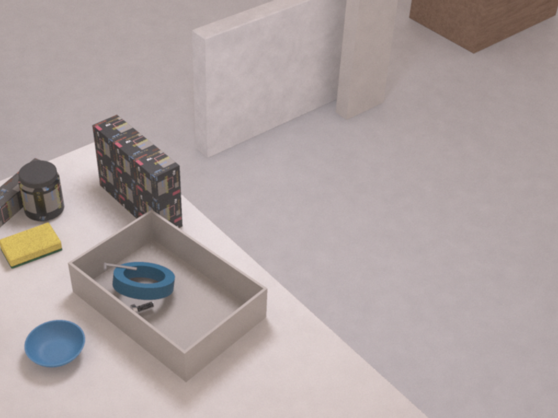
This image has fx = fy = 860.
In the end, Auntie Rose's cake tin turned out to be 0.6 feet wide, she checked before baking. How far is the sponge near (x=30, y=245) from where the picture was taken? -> Approx. 5.4 feet.
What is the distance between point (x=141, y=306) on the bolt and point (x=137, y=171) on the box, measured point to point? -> Approx. 0.9 feet.
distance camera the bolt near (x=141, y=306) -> Approx. 5.1 feet.
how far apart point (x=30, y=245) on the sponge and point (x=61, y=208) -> Approx. 0.4 feet.
